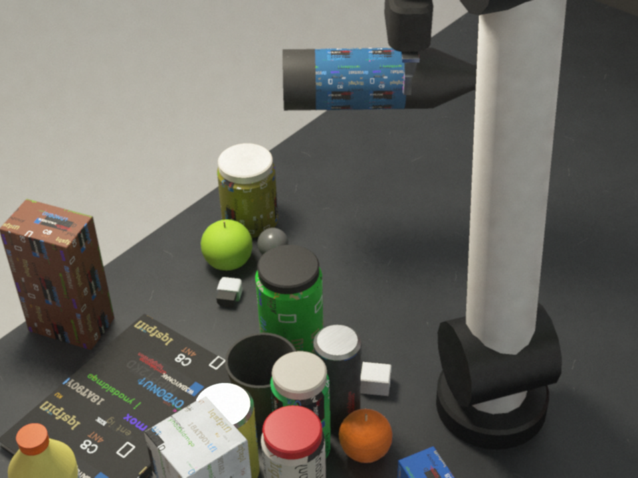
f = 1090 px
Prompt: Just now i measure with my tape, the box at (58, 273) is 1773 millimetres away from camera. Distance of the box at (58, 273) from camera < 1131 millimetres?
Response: nope

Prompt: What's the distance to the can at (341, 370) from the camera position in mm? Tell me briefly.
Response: Depth: 1640 millimetres.

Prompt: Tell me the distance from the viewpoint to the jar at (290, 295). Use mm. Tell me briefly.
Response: That's 1751 millimetres.

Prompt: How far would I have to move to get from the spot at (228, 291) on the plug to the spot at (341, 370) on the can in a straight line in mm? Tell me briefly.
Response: 380 millimetres

